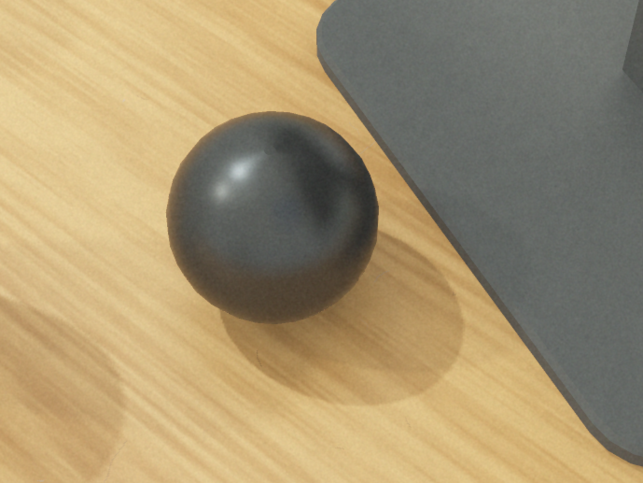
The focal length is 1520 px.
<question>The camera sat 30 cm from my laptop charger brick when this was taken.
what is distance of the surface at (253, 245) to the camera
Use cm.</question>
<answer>Approximately 44.6 cm.</answer>
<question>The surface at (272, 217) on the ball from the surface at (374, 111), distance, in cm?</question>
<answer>That's roughly 10.2 cm.</answer>
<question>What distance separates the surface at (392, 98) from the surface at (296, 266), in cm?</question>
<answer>approx 11 cm</answer>
